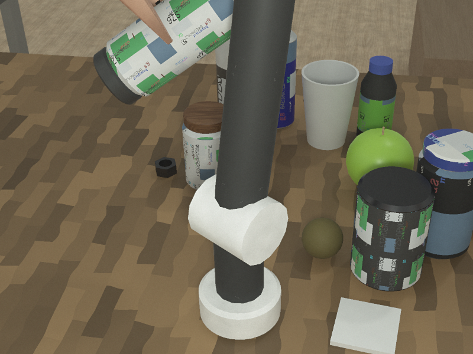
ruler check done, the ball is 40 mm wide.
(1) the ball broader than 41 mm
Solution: no
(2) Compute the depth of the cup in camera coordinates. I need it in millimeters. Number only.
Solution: 826
